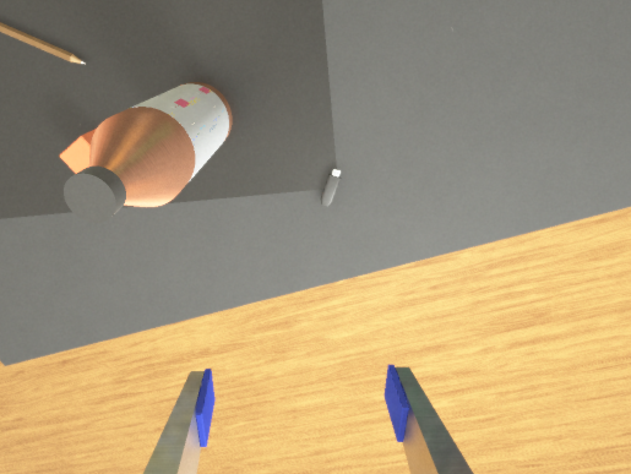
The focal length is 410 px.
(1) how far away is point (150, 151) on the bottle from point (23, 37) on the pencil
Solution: It's about 0.251m.
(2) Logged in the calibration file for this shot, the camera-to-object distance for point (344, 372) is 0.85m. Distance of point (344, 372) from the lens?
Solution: It's 0.85m, as stated.
